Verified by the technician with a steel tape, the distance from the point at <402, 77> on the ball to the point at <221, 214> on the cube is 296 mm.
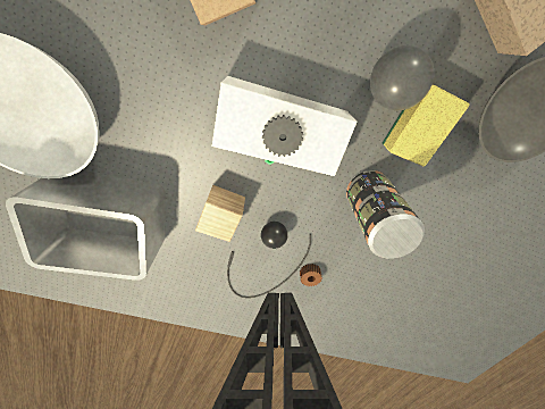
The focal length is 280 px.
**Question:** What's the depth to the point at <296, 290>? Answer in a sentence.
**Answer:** That's 592 mm.

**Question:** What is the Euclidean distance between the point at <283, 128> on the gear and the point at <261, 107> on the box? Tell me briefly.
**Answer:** Straight line: 36 mm.

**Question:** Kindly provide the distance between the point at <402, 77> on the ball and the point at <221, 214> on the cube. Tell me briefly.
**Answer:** Using the given value, 296 mm.

